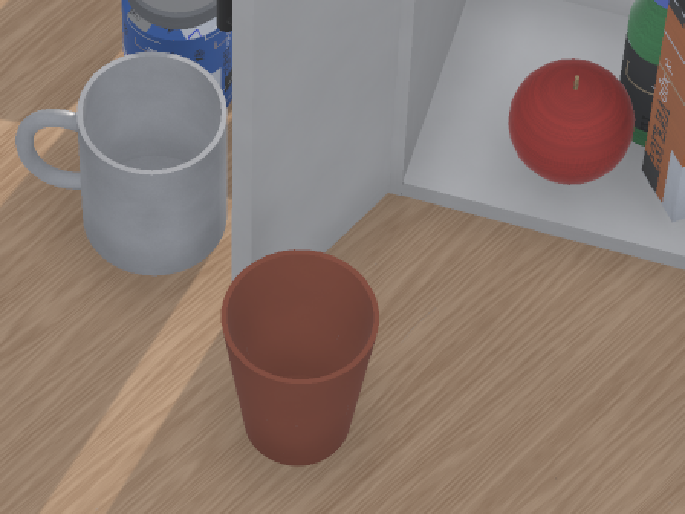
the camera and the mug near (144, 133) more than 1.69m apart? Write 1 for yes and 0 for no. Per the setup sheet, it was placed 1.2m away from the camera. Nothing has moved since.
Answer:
0.
